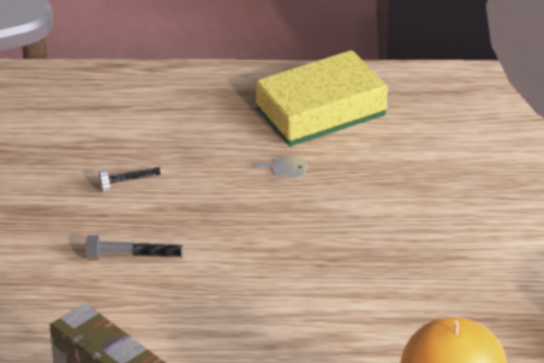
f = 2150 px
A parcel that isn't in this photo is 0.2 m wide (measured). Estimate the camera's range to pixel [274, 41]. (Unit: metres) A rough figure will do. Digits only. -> 3.2
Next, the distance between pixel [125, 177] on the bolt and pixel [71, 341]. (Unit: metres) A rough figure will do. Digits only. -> 0.3
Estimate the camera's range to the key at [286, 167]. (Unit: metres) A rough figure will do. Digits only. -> 1.9
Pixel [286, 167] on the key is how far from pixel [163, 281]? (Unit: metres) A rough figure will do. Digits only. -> 0.2
